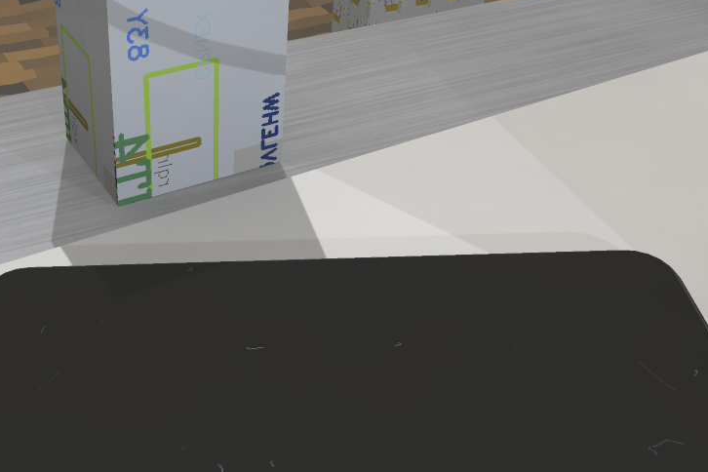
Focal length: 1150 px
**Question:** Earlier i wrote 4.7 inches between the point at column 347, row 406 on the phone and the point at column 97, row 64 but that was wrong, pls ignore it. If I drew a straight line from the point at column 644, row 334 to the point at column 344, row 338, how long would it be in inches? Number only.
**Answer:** 2.5

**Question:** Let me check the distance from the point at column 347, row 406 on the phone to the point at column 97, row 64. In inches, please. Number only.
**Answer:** 4.2

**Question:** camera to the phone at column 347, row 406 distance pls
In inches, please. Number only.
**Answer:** 8.8

